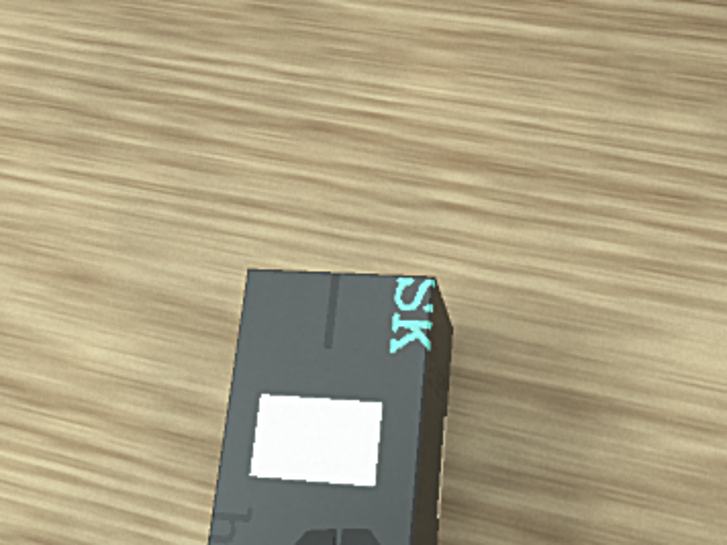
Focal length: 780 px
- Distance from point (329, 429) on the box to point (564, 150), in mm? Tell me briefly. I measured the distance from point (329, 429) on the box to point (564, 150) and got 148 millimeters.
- 148 millimeters, going by the figure you gave.
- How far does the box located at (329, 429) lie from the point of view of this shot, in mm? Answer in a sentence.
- The depth is 211 millimeters.
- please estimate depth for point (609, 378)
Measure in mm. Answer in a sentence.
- The camera is 264 millimeters from point (609, 378).
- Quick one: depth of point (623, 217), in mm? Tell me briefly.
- Depth: 281 millimeters.
